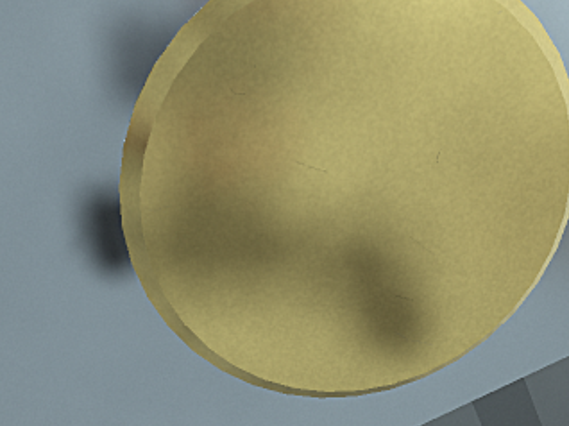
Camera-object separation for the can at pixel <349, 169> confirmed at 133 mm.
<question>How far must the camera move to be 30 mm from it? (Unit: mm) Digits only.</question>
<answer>103</answer>
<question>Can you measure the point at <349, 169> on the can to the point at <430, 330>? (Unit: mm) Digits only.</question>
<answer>48</answer>
